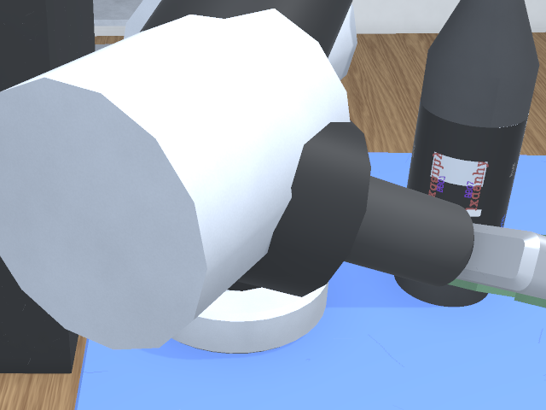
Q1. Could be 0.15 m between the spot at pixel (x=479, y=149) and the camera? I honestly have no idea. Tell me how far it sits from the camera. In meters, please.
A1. Approx. 0.61 m.

